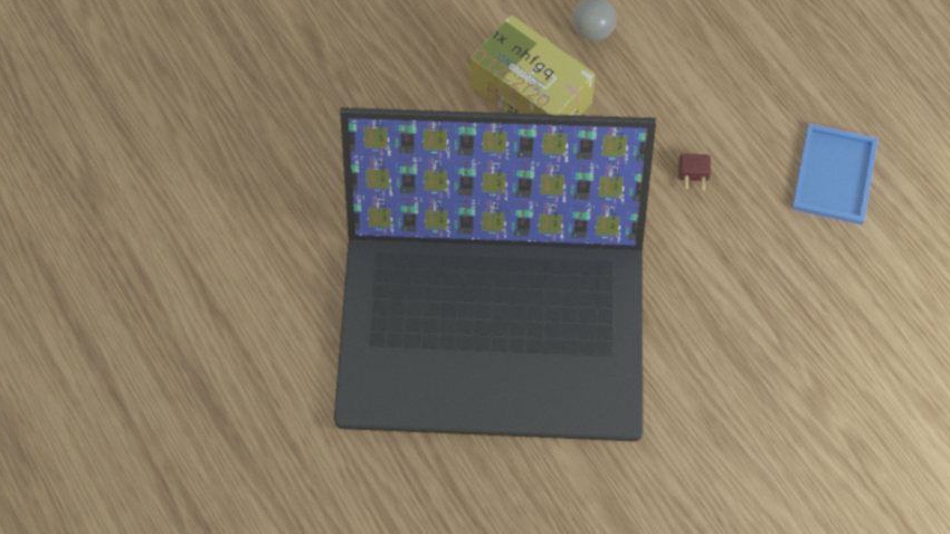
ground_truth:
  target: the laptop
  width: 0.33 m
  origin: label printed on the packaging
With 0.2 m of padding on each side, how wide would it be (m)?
0.73 m
